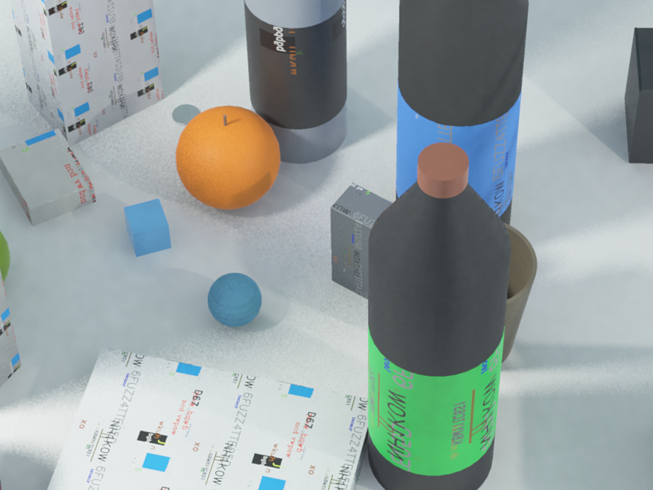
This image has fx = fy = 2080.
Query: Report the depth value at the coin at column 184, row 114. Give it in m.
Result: 1.66 m
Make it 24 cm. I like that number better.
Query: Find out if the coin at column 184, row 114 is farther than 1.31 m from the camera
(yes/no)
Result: Yes
